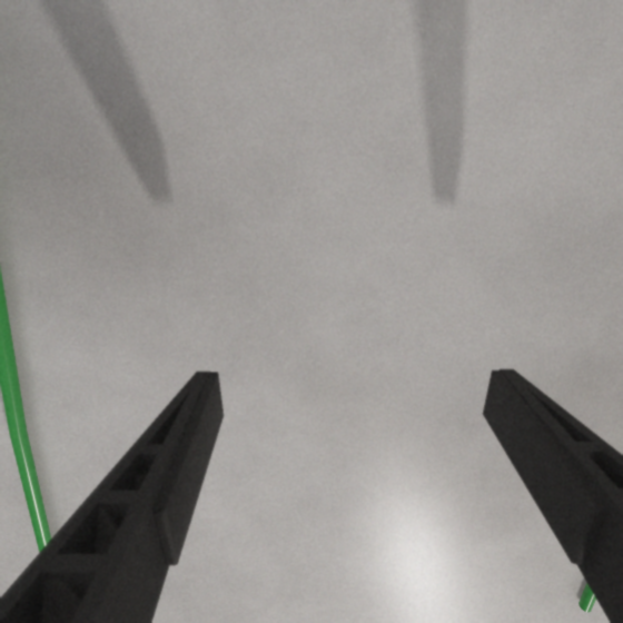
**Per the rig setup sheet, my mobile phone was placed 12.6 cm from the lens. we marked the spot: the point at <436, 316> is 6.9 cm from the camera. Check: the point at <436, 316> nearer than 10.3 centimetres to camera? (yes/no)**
Yes.

